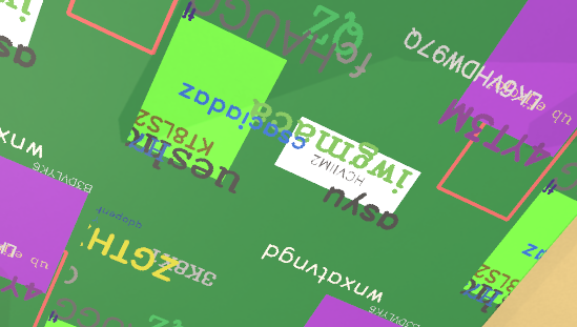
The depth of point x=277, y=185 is 0.128 m.
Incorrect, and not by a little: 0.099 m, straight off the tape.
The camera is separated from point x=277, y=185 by 0.099 m.
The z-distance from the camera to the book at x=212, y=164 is 0.097 m.
